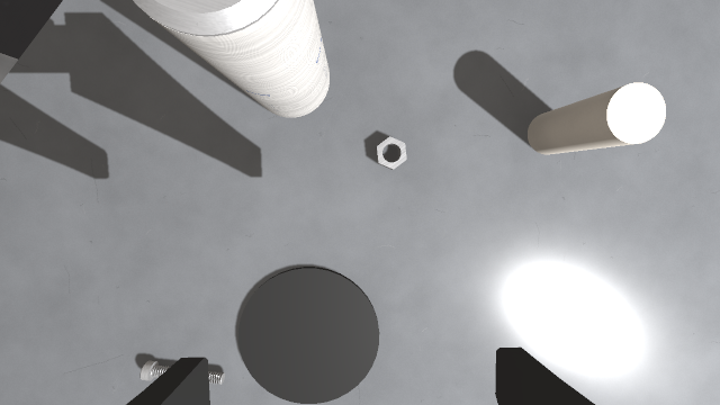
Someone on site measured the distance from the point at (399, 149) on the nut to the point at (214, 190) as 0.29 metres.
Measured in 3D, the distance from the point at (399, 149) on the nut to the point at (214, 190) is 0.29 metres.
